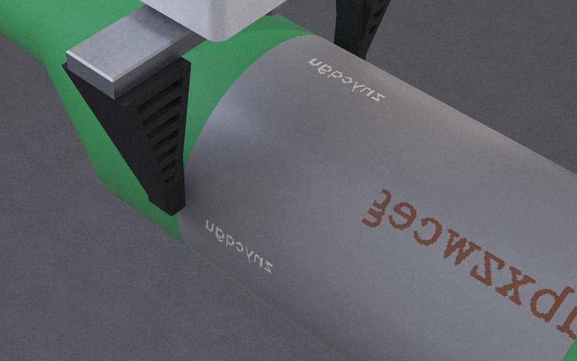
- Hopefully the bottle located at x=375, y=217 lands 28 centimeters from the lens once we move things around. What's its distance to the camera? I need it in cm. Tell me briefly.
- 23.7 centimeters, roughly.
